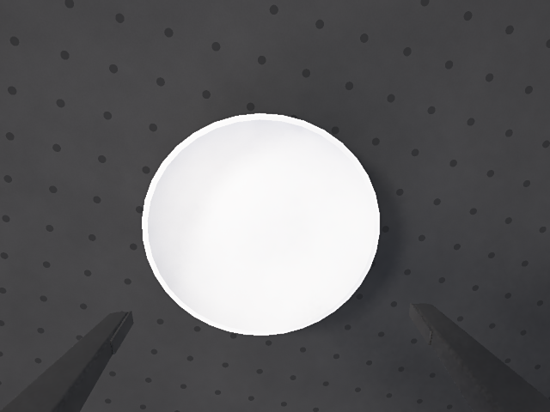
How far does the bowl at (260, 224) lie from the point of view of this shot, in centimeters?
22.4 centimetres

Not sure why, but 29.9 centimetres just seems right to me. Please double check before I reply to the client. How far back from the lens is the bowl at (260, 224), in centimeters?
22.4 centimetres

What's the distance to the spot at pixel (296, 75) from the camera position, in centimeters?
20.1 centimetres

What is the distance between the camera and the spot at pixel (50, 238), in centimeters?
22.5 centimetres

